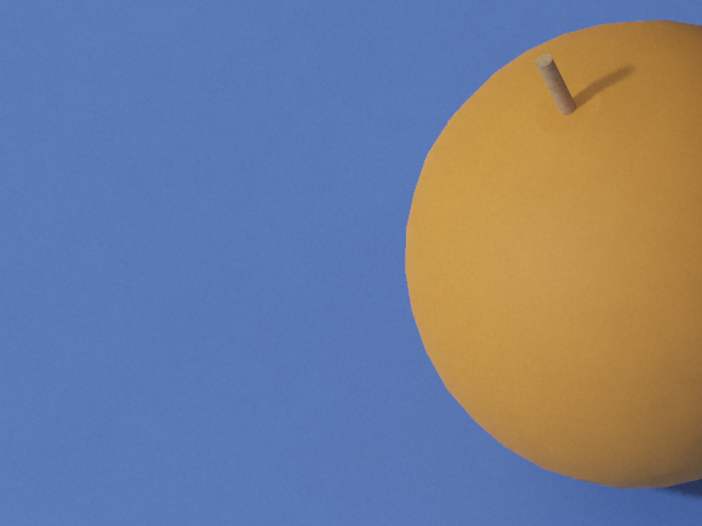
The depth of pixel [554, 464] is 83.2cm.
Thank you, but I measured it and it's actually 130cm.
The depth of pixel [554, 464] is 130cm.
